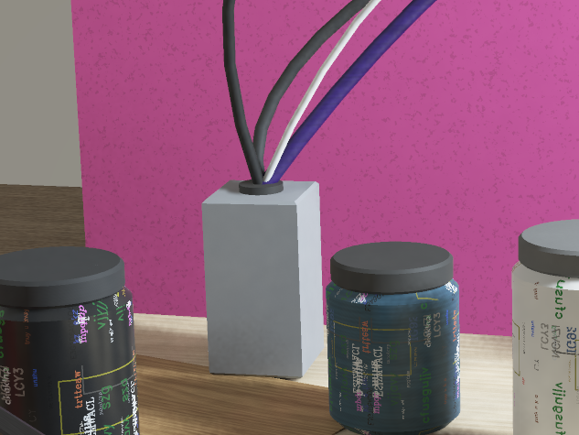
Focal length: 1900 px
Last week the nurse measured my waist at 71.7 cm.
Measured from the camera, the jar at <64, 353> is 98.7 cm away.
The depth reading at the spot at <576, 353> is 102.3 cm.
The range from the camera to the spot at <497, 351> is 131.2 cm.
